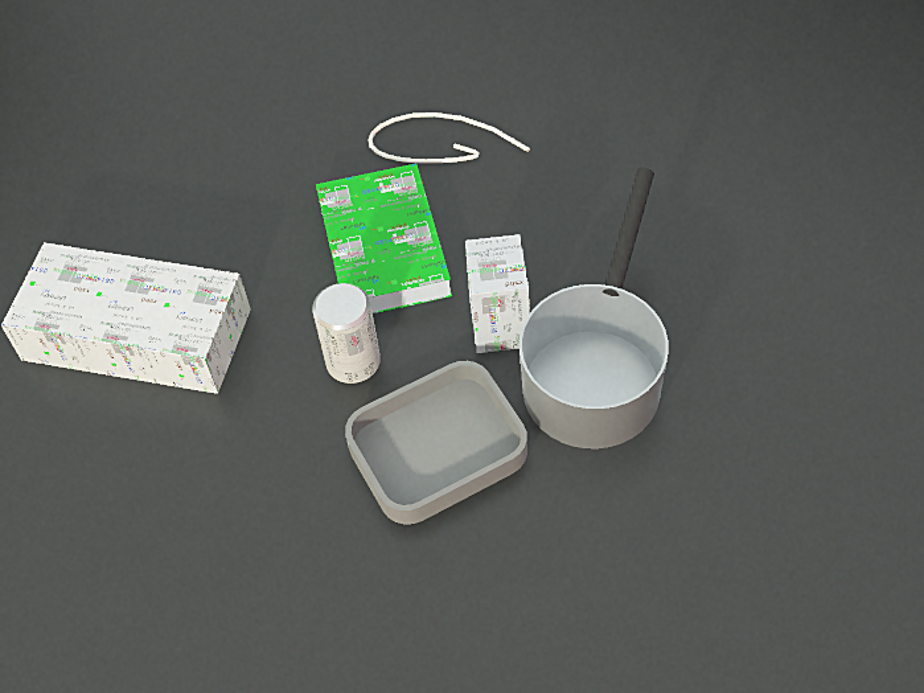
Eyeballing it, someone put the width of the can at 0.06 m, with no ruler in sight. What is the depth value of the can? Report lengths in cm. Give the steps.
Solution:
Real size: about 6.2 cm
Opposite edges: (320, 338), (374, 327)
Size in the image = sqrt((374 - 320)^2 + (338 - 327)^2) = 55 px
Focal length: about 1340 px
Depth = focal length * real size / size in the image = 1340 * 6.2 / 55 = 151.1 cm
